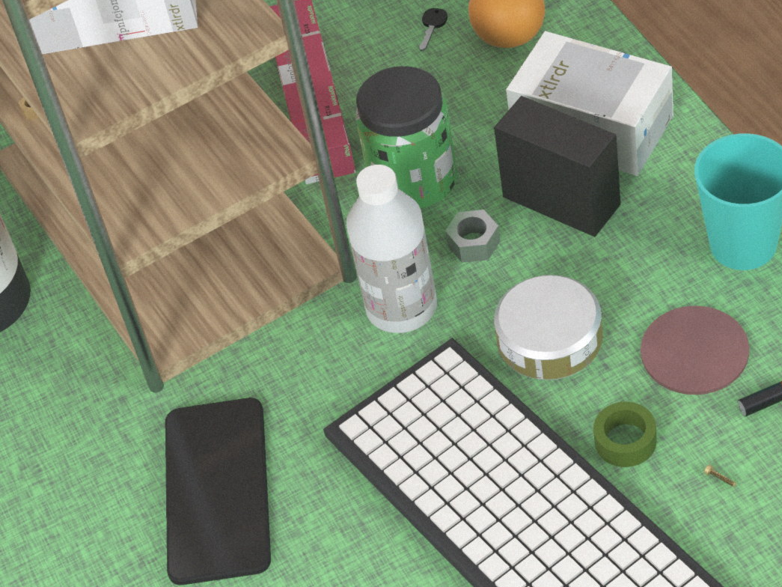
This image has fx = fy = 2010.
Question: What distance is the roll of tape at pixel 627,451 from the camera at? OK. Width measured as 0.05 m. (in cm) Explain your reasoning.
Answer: Actual size = 5.0 cm, as given
Endpoints: (594, 434), (655, 434)
Size in the image = 655 - 594 = 61 px
Distance = focal length · actual size / size in the image = 2010 · 5.0 / 61 = 164.8 cm
